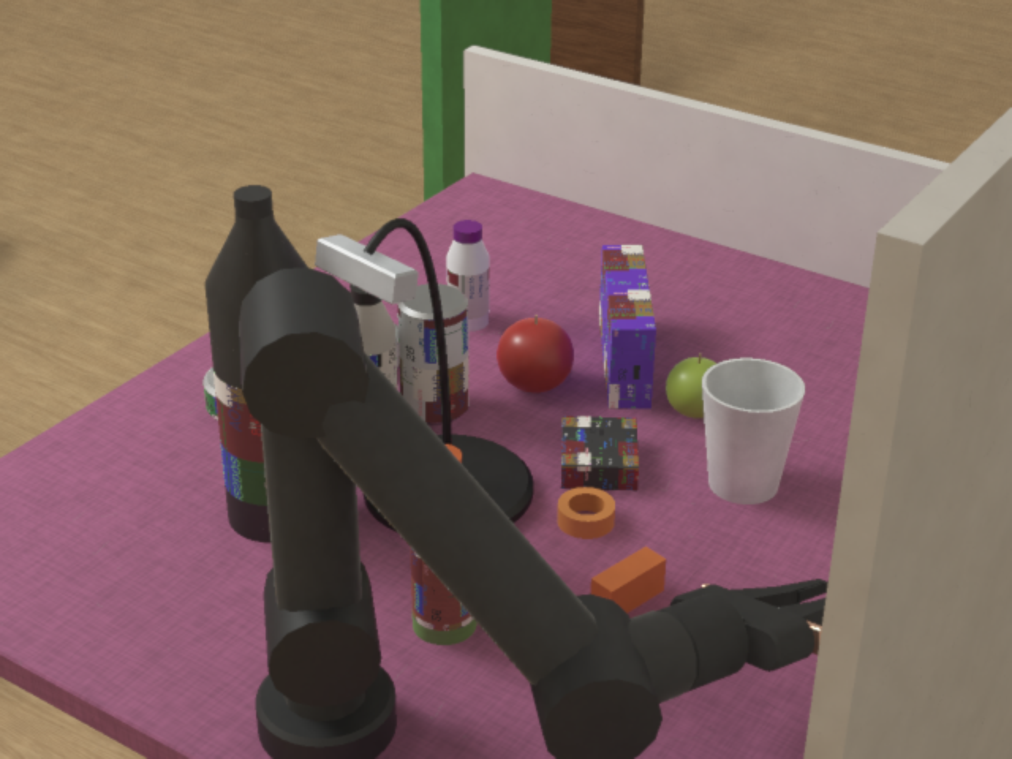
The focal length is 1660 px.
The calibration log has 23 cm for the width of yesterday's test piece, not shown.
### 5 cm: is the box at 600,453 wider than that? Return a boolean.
true

